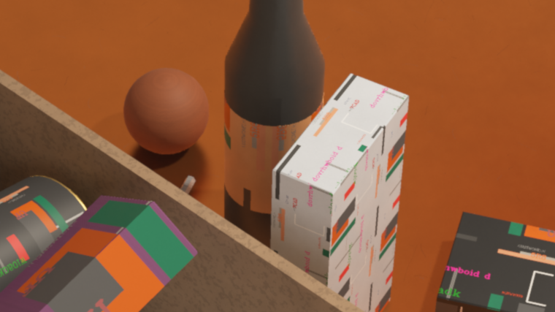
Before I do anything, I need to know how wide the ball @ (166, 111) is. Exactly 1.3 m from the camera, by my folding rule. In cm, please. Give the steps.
Distance from the camera: about 130.0 cm (your figure)
Edges: (123, 111), (208, 111)
Span in the image = 208 - 123 = 85 px
Focal length: about 2020 px
True span = distance from the camera * span in the image / focal length = 130.0 * 85 / 2020 = 5.5 cm
